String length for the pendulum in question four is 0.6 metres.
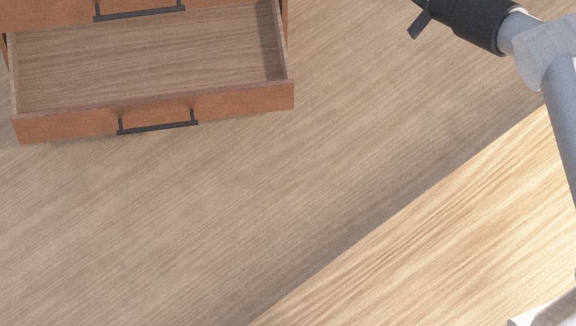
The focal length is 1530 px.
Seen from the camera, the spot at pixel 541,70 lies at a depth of 1.8 metres.
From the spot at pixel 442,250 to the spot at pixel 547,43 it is 0.5 metres.
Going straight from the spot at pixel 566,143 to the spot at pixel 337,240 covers 1.5 metres.
